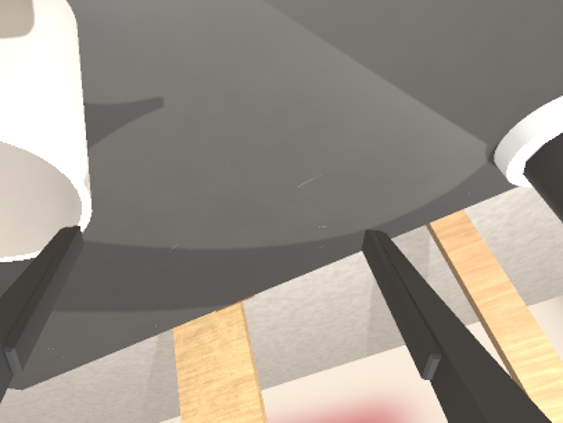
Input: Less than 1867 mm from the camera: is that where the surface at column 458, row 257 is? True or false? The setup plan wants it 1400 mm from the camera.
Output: True.
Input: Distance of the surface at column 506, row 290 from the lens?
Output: 1299 mm.
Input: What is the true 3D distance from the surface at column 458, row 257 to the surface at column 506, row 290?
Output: 151 mm.
